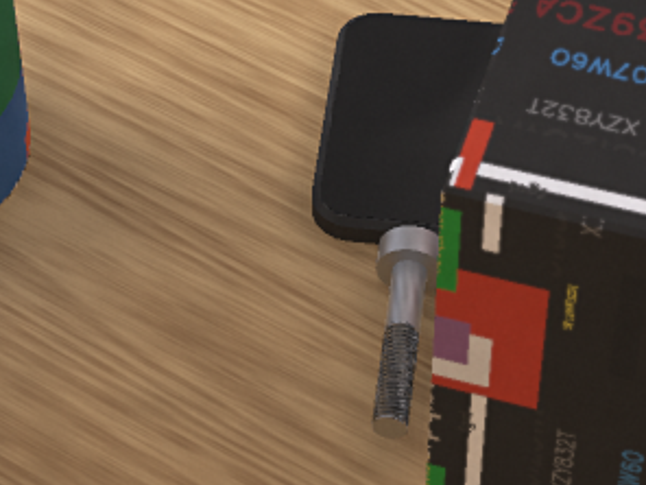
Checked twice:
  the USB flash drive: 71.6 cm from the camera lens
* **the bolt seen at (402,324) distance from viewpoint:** 56.3 cm
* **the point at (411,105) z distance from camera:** 60.9 cm
